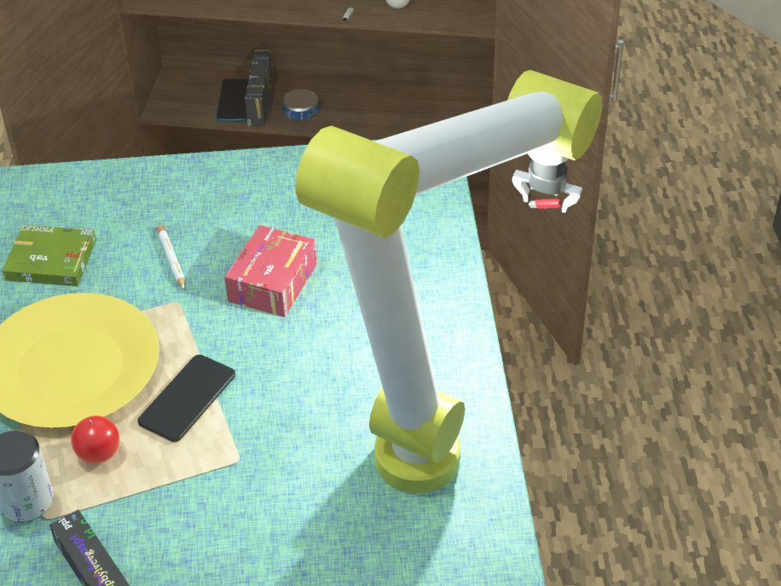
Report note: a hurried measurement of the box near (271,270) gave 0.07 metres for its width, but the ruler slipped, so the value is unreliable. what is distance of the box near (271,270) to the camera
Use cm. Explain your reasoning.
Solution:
Actual size ≈ 10.8 cm
Opposite edges: (241, 252), (302, 289)
Size in the image = sqrt((302 - 241)^2 + (289 - 252)^2) = 71 px
Focal length ≈ 1450 px
Depth = focal length * actual size / size in the image = 1450 * 10.8 / 71 = 220.6 cm
